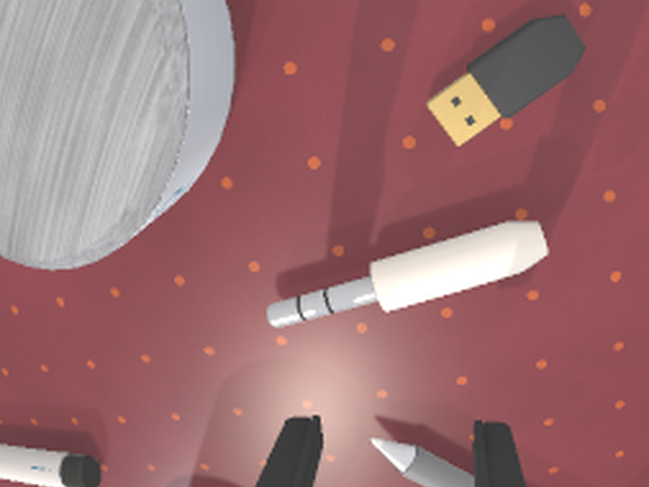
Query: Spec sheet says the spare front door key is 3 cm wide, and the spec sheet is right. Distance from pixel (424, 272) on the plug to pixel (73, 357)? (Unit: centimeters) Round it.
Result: 12
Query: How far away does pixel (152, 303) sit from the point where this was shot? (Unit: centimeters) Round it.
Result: 15
